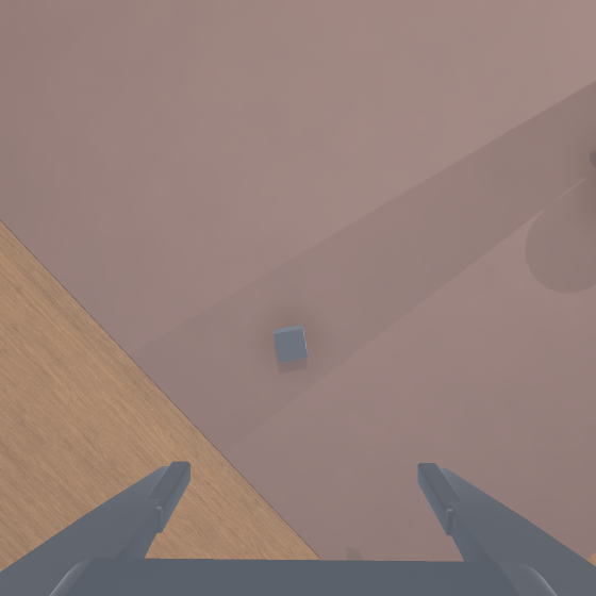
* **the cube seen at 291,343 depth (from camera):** 42.5 cm
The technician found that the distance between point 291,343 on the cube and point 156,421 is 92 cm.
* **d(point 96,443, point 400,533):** 101.3 cm
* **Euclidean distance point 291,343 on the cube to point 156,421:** 92 cm
